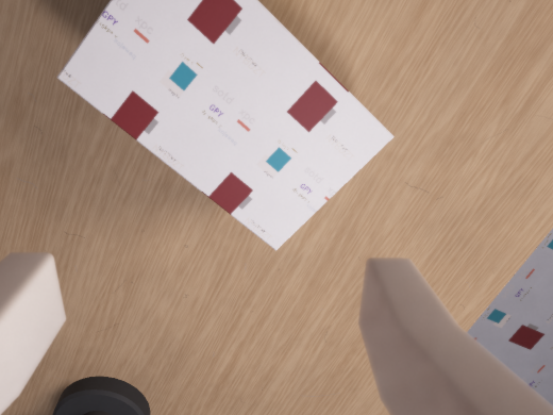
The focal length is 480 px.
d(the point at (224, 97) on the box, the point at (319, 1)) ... 4.8 inches
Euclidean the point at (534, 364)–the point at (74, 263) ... 51 inches
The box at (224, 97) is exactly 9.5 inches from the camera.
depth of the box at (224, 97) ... 9.5 inches
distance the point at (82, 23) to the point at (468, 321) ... 15.3 inches
